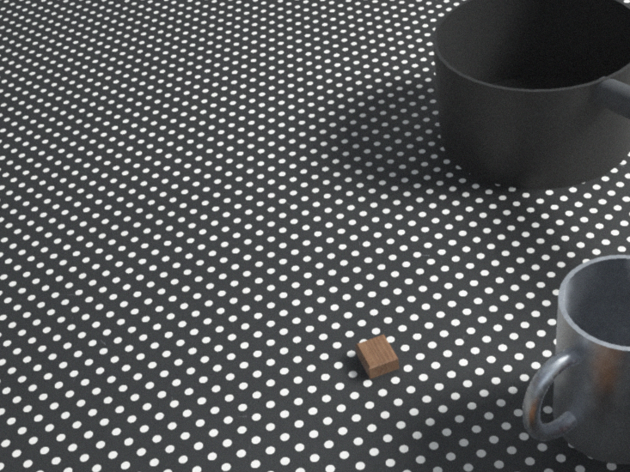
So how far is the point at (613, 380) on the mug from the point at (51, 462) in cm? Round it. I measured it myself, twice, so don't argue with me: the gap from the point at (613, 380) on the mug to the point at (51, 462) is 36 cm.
36 cm
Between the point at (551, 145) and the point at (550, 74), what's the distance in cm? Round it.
17 cm
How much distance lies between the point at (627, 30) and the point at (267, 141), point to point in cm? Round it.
33 cm
